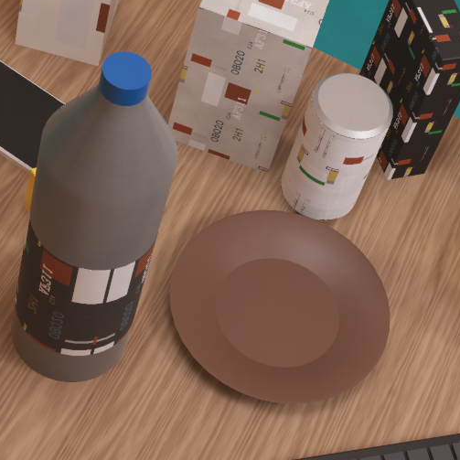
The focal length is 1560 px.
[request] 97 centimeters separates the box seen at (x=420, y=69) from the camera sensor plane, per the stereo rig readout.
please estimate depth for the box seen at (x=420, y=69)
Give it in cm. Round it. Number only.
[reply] 97
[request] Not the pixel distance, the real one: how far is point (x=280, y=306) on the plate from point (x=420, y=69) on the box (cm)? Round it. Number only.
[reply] 17
